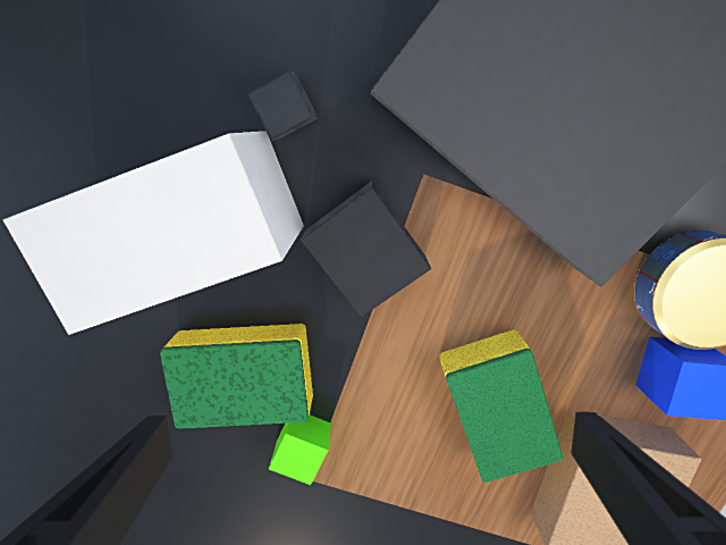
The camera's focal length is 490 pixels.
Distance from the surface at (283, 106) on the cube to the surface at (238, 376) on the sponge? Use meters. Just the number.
0.197
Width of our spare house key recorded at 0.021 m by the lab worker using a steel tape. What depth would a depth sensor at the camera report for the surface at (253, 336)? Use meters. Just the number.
0.374
